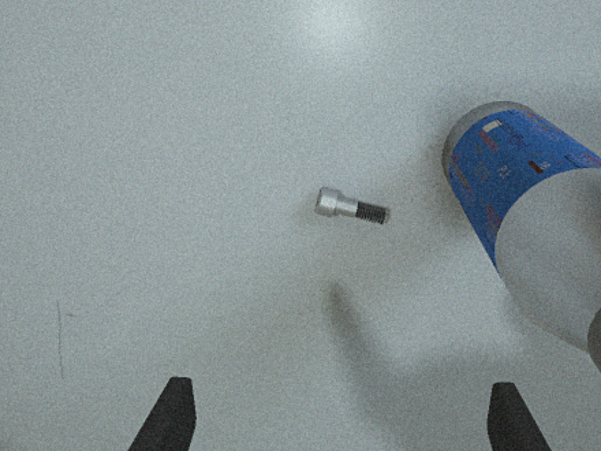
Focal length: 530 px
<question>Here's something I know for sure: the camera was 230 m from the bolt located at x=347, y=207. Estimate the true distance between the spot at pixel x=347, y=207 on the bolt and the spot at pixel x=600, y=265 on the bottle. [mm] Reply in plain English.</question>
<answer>They're about 122 millimetres apart.</answer>
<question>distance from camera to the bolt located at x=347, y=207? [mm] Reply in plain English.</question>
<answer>I think there's been a mix-up: it looks like 230 millimetres, not 230 m.</answer>
